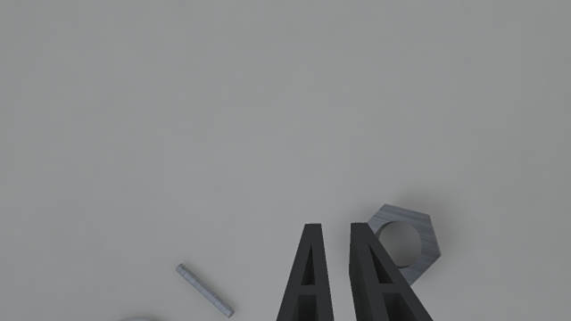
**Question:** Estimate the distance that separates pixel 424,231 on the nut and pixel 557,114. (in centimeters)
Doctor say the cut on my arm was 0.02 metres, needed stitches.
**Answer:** 7.8 cm

